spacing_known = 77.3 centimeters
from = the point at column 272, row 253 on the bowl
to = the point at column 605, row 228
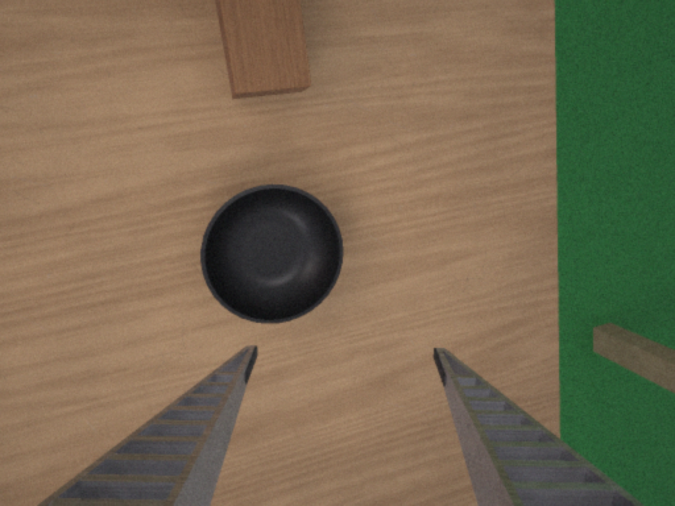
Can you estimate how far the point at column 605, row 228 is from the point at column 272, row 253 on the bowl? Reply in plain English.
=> In the real scene, the point at column 272, row 253 on the bowl and the point at column 605, row 228 are separated by 77.3 centimeters, point to point.
